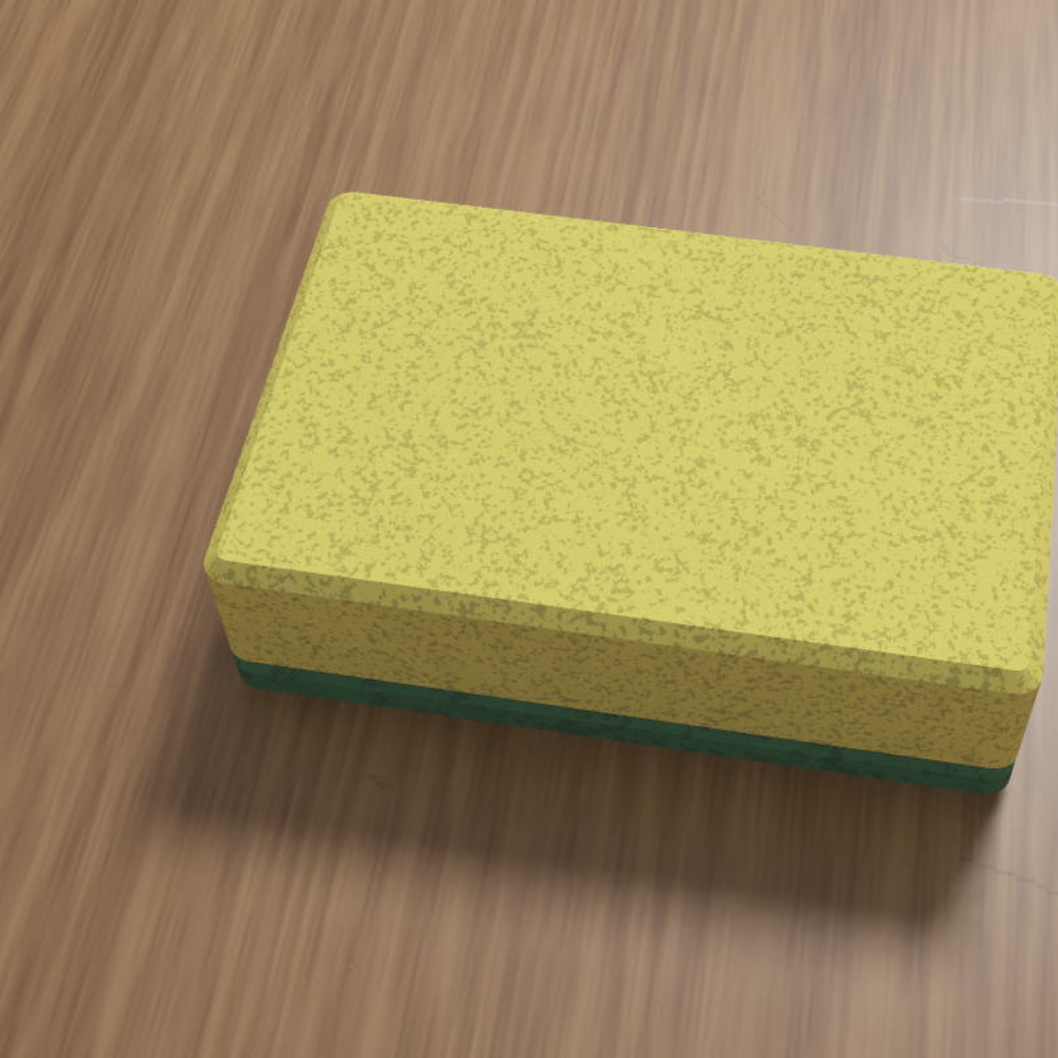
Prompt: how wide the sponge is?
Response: 7 centimetres

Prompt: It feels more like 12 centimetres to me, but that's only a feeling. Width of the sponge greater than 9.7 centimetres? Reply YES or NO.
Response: NO

